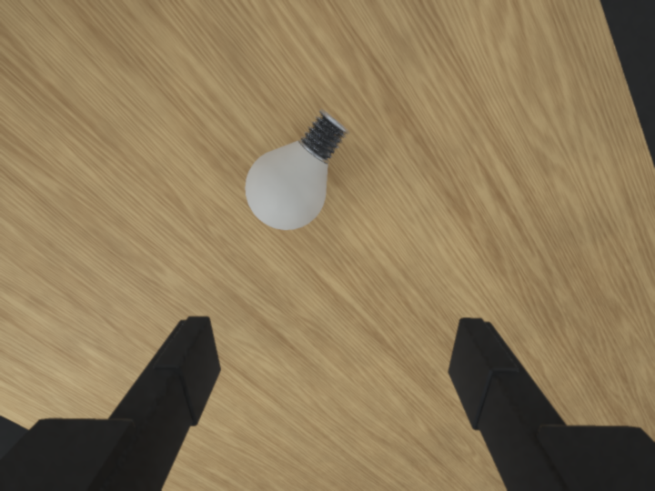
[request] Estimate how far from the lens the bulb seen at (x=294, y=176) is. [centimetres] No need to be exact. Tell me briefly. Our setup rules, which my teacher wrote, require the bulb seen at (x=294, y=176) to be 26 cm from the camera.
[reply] 19 cm or so.
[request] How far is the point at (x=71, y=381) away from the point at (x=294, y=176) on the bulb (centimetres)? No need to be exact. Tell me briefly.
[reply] Looks like 39 cm.
